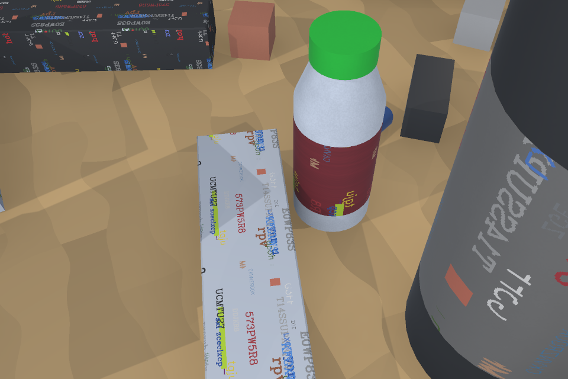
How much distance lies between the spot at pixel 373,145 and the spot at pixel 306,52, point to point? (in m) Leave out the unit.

0.164

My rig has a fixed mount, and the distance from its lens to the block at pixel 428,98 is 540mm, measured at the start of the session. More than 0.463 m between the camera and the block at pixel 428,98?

yep

